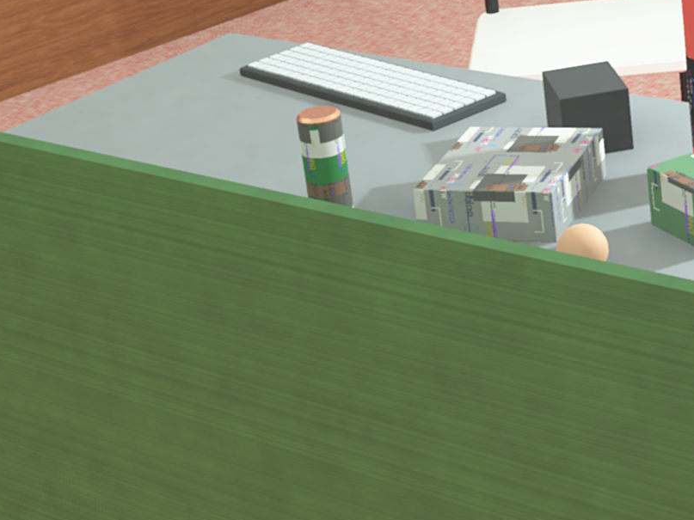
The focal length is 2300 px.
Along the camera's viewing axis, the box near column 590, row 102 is 2.8 m out.
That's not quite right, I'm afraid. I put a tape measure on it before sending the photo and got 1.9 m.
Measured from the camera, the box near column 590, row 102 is 1.9 m away.
